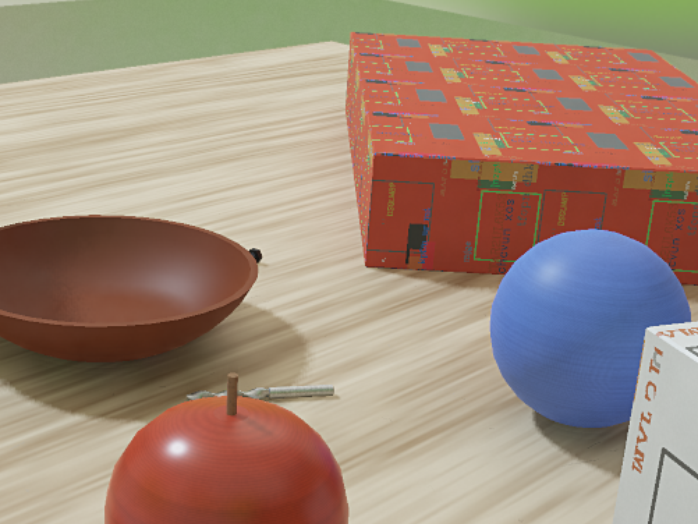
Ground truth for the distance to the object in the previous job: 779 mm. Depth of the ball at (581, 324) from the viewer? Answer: 385 mm
